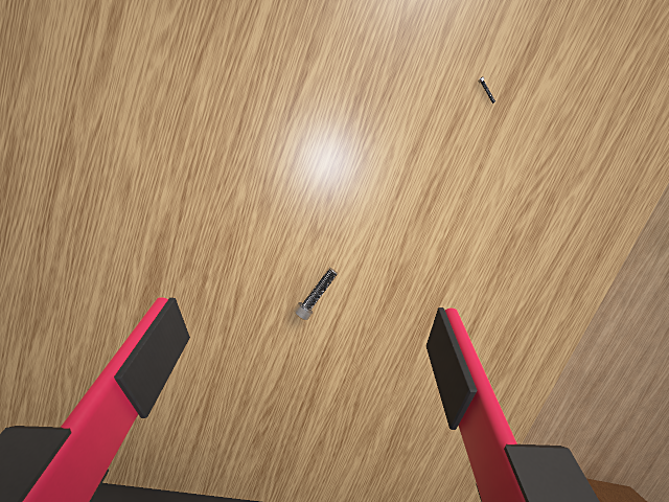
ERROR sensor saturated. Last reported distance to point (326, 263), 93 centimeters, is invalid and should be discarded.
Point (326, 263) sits 25.4 centimeters from the camera.
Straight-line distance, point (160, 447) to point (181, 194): 23.1 centimeters.
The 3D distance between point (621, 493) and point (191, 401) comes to 245.7 centimeters.
